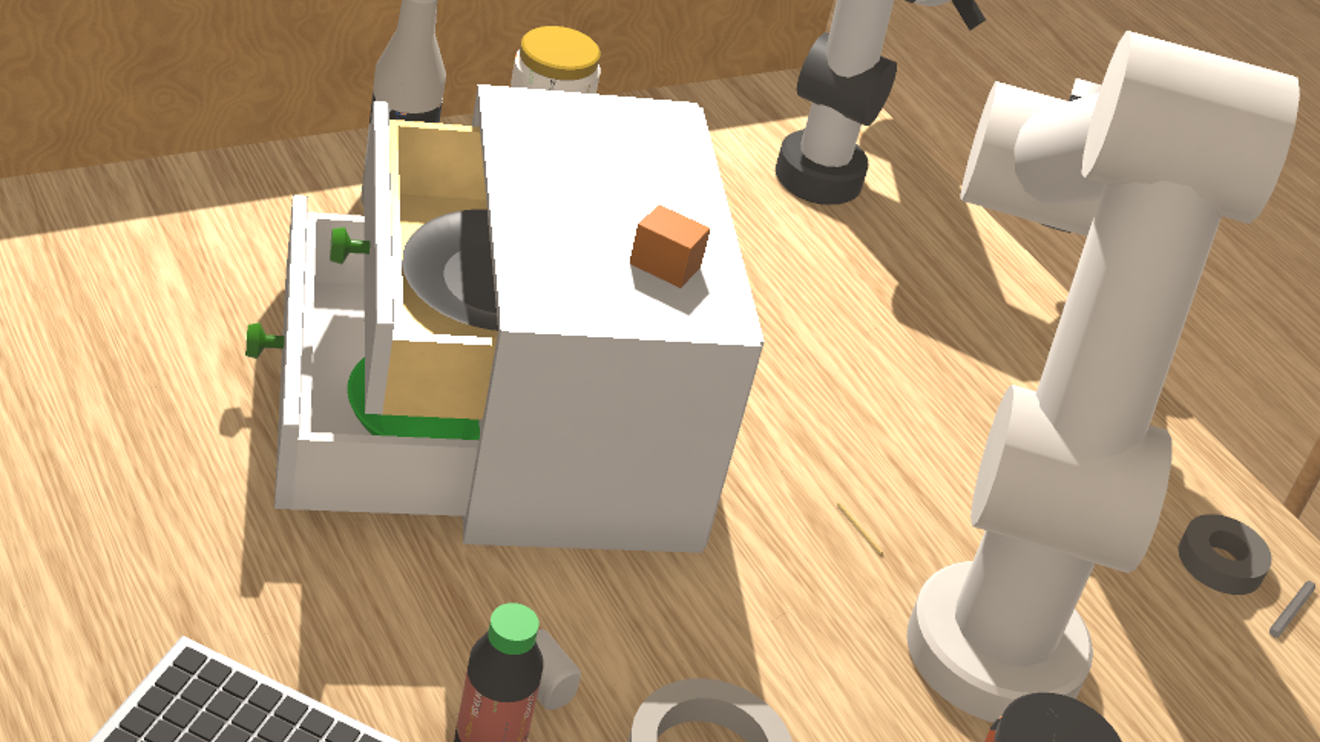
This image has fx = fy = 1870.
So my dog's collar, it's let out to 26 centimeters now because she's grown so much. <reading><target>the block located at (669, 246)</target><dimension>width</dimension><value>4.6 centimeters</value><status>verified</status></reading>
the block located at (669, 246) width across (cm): 4.6
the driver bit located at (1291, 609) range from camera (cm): 135.2
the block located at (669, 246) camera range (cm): 121.8
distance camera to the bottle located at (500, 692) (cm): 108.2
